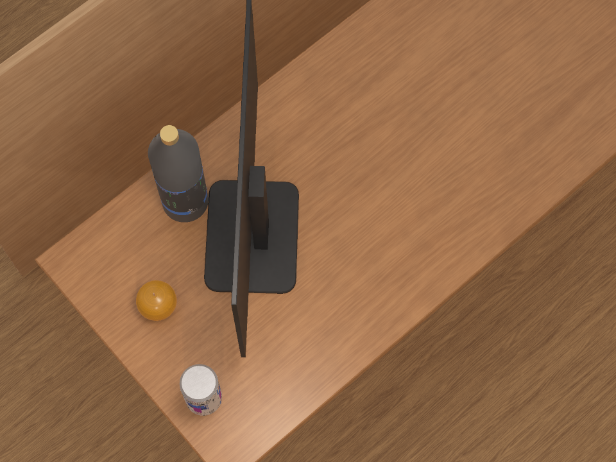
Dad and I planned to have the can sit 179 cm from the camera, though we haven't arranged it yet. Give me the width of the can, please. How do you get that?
Distance ~ 218.6 cm
Edges: (183, 395), (219, 383)
Size in the image = sqrt((219 - 183)**2 + (395 - 383)**2) = 38 px
Focal length ~ 1290 px
True size = distance * size in the image / focal length = 218.6 * 38 / 1290 = 6.4 cm
